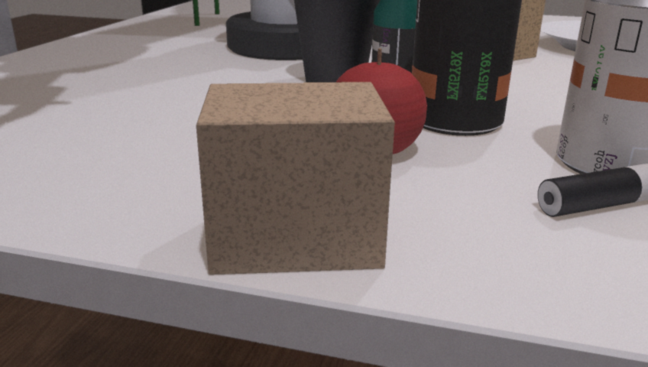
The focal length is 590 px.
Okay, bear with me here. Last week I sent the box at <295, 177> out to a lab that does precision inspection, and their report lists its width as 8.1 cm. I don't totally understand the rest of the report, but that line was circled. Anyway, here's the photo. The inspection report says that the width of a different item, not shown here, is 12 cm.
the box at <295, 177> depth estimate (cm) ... 25
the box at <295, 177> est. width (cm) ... 8.1
